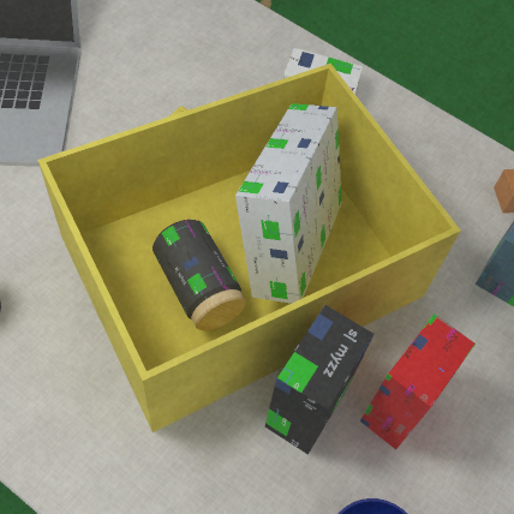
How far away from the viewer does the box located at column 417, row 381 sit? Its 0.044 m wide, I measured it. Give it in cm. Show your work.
Real span = 4.4 cm (from the question)
Edges: (394, 365), (436, 397)
Span in the image = sqrt((436 - 394)^2 + (397 - 365)^2) = 53 px
Focal length: about 700 px
Distance from the camera = focal length * real span / span in the image = 700 * 4.4 / 53 = 58.1 cm
